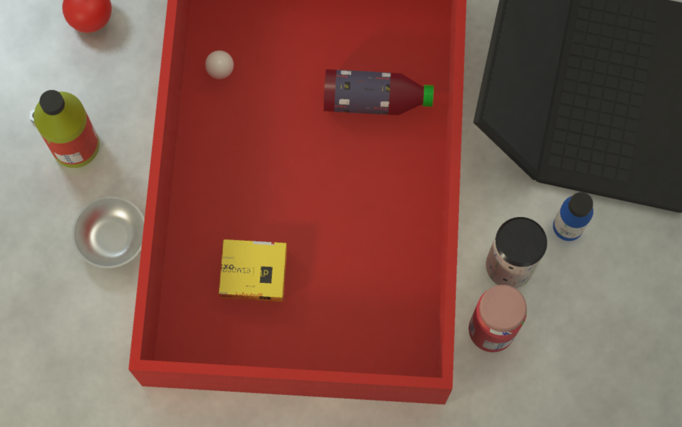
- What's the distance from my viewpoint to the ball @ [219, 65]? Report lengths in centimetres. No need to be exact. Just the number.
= 185
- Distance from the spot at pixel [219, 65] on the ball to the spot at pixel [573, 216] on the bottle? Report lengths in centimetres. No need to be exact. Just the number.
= 53
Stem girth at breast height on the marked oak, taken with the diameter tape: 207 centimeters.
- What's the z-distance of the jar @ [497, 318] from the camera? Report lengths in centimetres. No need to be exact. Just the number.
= 165
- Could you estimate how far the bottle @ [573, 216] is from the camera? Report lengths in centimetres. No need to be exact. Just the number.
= 174
